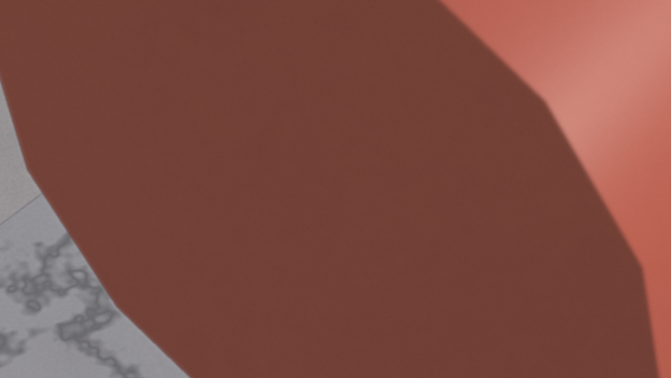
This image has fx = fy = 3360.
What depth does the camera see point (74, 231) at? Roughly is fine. Approximately 0.44m.
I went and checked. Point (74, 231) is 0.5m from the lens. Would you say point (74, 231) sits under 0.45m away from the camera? No.
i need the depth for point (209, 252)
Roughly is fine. Approximately 0.48m.
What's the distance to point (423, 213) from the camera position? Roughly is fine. Approximately 0.44m.
